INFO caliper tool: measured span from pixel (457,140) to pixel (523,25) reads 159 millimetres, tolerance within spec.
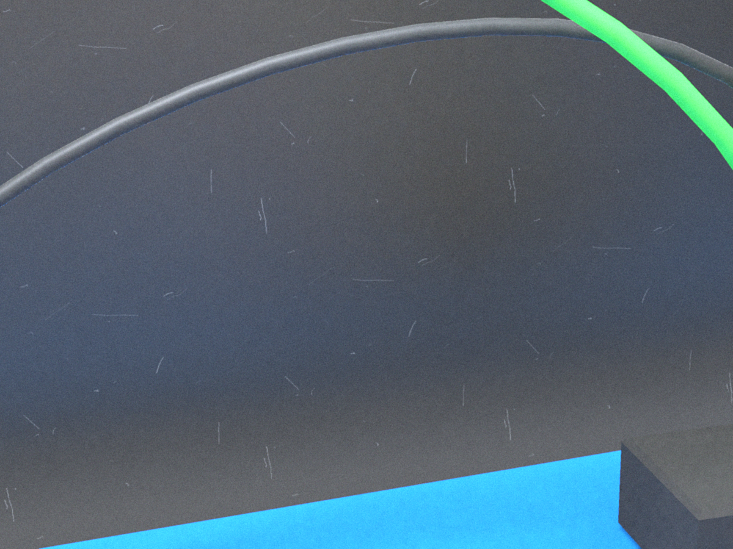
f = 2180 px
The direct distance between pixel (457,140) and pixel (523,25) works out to 159 millimetres.
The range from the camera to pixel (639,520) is 690 millimetres.
